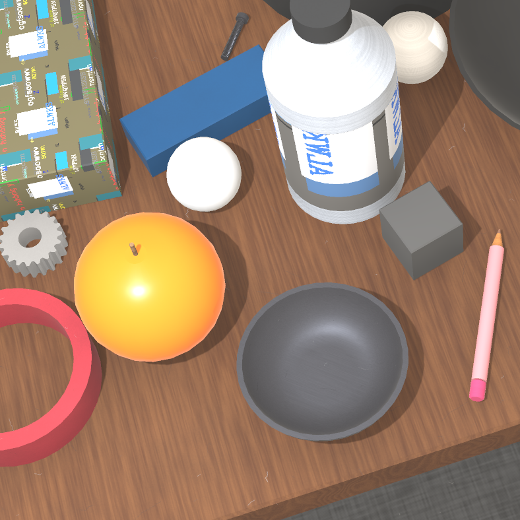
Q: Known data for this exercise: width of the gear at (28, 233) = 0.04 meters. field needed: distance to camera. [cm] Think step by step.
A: True span: about 4.0 cm (from the question)
Endpoints: (4, 259), (61, 227)
Span in the image = sqrt((61 - 4)^2 + (259 - 227)^2) = 65 px
Focal length: about 1470 px
Depth = focal length * true span / span in the image = 1470 * 4.0 / 65 = 90.5 cm
